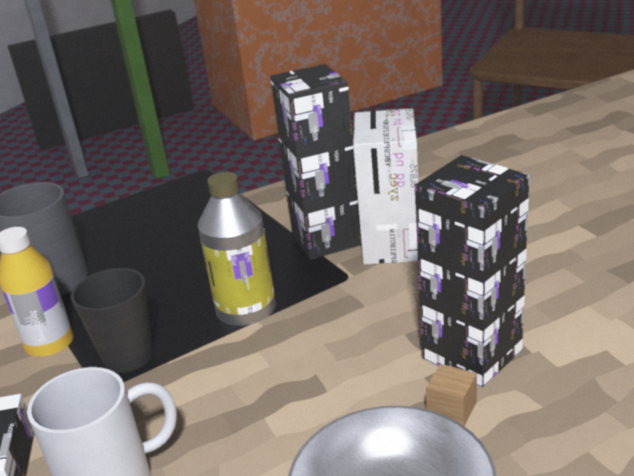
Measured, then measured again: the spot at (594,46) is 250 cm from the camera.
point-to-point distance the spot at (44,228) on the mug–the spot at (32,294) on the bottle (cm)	11.8
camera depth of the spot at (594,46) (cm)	250
